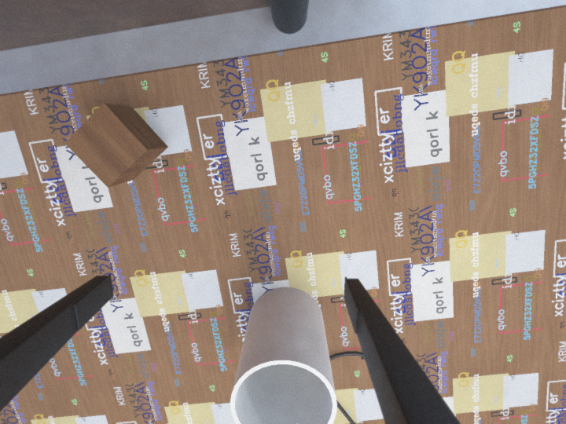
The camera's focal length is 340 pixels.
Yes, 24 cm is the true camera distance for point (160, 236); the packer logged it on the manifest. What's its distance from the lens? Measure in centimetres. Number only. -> 24
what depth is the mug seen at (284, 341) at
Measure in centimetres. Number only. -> 18.4
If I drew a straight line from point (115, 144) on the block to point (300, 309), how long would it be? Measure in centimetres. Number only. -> 15.1
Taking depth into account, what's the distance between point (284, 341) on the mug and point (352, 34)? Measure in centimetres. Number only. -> 65.3
